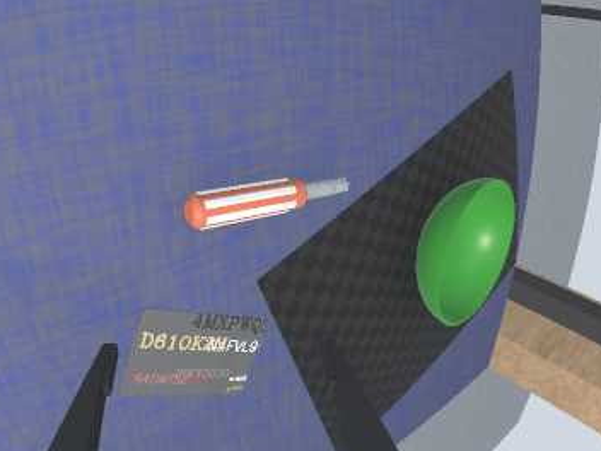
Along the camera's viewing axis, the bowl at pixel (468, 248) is 40 cm out.
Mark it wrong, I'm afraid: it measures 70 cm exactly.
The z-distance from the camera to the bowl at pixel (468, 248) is 70 cm.
